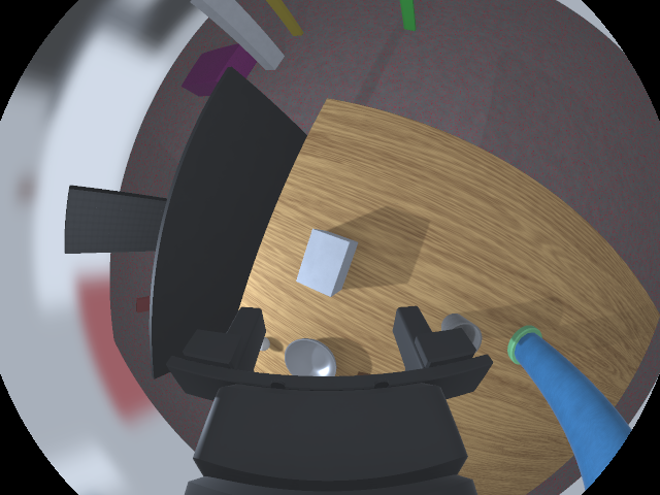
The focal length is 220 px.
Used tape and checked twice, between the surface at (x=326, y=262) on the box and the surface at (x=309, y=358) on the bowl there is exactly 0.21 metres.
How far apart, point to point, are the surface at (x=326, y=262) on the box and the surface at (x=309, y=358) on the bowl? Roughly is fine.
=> 0.21 metres
